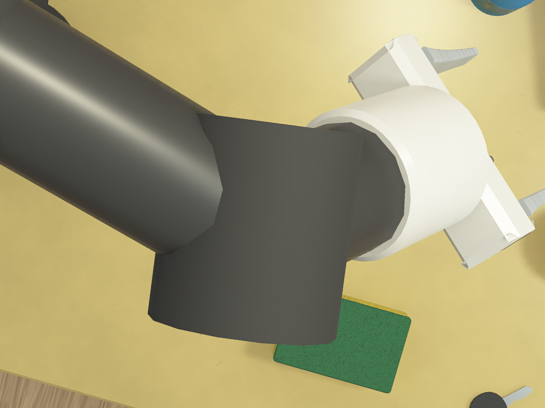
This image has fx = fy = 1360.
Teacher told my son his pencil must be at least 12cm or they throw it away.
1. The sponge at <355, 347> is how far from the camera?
96.7cm.
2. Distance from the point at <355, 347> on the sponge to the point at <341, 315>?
About 2.5cm, straight-line.
